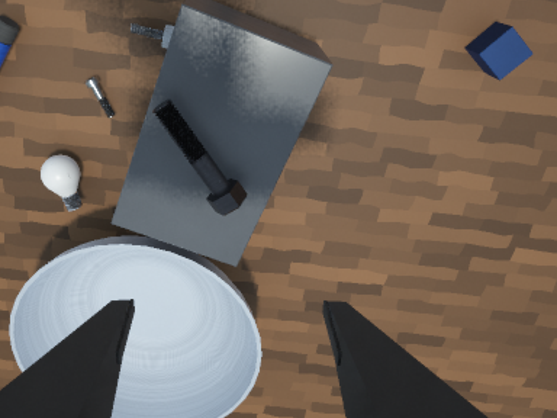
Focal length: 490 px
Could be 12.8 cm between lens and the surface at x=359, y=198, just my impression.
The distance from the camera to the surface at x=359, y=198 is 36.9 cm.
